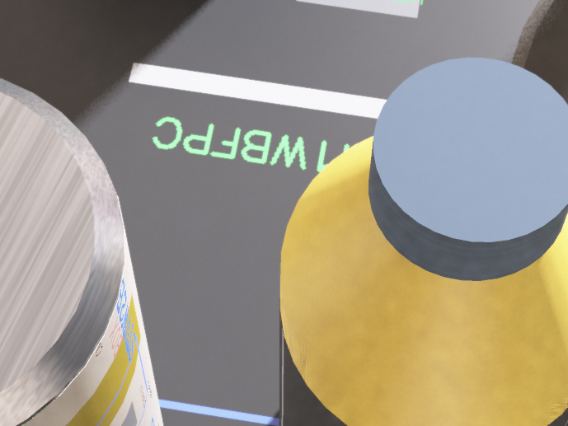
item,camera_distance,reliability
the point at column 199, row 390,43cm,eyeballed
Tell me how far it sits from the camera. 35.3cm
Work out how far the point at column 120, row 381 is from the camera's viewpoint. 25.3cm
